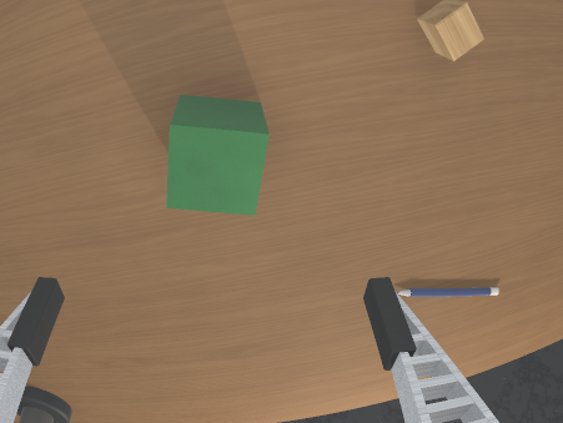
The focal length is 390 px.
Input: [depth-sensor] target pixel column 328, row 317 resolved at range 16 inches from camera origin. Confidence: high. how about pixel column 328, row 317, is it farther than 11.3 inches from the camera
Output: Yes
